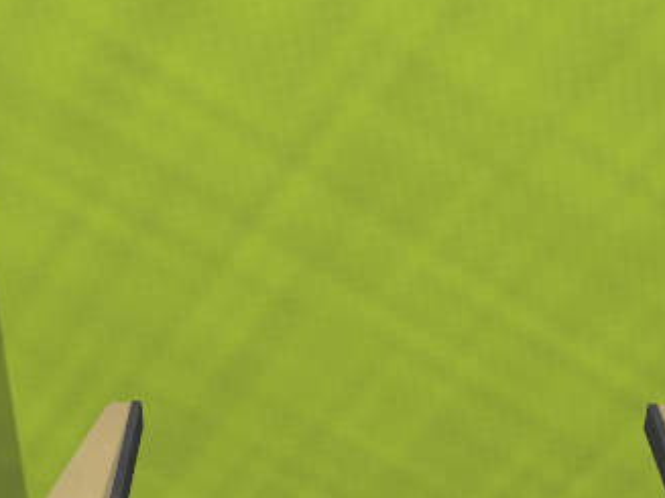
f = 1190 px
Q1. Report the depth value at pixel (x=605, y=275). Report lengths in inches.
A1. 7

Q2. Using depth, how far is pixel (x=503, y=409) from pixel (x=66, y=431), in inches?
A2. 2.8

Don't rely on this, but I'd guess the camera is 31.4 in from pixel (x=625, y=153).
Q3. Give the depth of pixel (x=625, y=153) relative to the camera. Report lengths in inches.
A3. 6.5

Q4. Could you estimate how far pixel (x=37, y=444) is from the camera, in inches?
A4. 7.7

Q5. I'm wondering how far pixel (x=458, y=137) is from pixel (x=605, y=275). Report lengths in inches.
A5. 1.3

